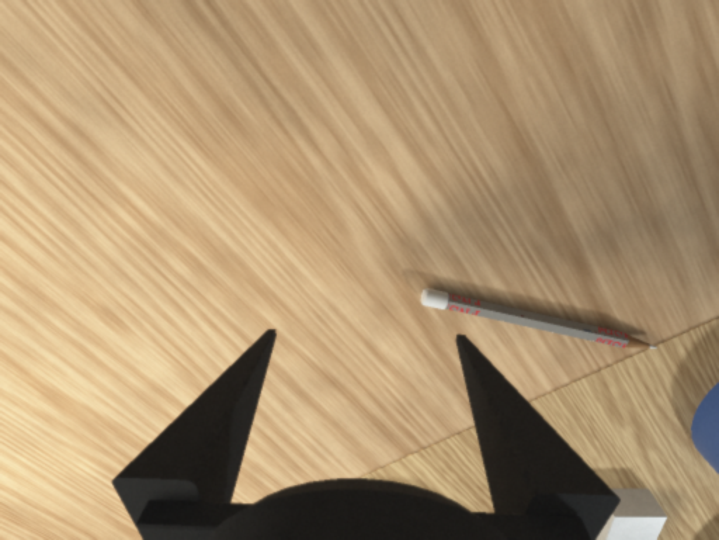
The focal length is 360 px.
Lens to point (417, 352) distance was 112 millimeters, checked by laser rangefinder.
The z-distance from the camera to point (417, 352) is 112 millimeters.
